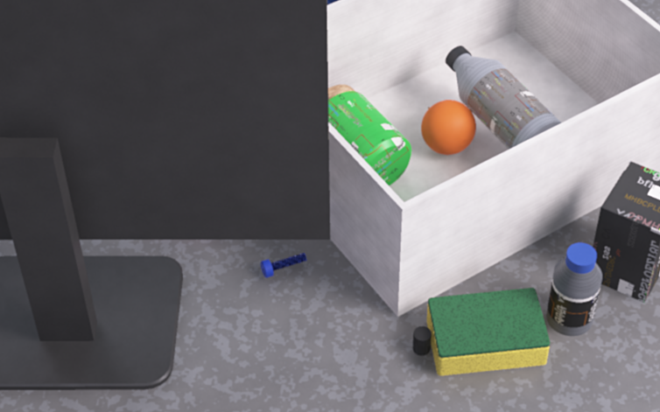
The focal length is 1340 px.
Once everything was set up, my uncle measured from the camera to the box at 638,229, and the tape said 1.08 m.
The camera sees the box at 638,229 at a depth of 1.08 m.
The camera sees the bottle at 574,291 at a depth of 1.07 m.
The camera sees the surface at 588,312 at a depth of 1.09 m.
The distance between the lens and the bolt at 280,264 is 1.16 m.
